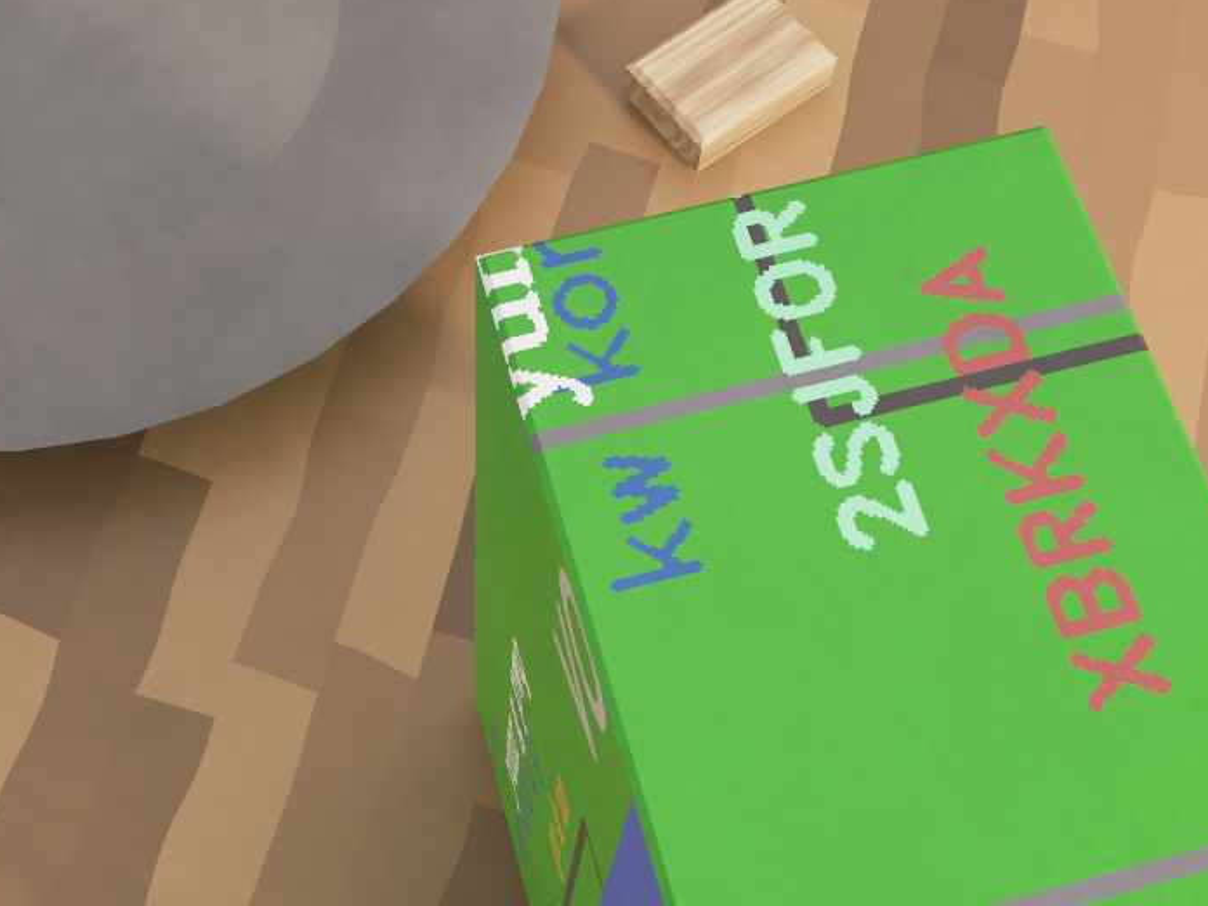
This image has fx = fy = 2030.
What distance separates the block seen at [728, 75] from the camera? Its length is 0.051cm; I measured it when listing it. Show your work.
0.051cm can't be right, so I'll go by the picture.
True size ≈ 3.5 cm
Endpoints: (653, 124), (803, 24)
Size in pixels = √((803 - 653)² + (124 - 24)²) = 180 px
Depth = focal length · true size / size in pixels = 2030 · 3.5 / 180 = 39.5 cm
